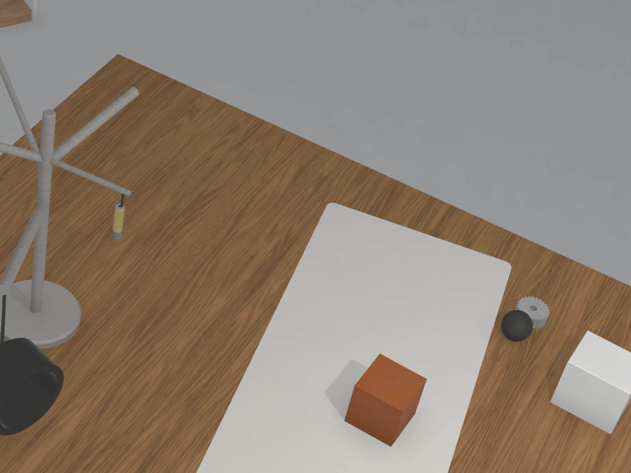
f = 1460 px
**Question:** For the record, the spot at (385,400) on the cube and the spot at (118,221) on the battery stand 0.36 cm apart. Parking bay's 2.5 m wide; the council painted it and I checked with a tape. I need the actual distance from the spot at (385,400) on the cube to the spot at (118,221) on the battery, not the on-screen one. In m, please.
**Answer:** That 0.36 cm doesn't fit this picture. I'd estimate 0.36 m.

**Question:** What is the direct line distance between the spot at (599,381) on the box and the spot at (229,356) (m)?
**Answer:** ~0.44 m

